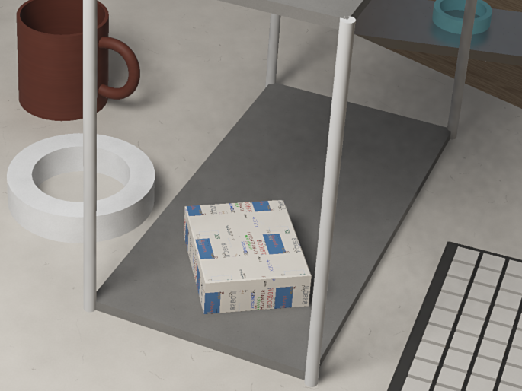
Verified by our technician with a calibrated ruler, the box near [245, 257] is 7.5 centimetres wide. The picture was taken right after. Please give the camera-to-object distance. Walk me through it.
Actual size ≈ 7.5 cm (your figure)
Edges: (190, 260), (302, 252)
Apparent size = sqrt((302 - 190)^2 + (260 - 252)^2) = 112 px
Focal length ≈ 1440 px
Depth = focal length * actual size / apparent size = 1440 * 7.5 / 112 = 96.4 cm
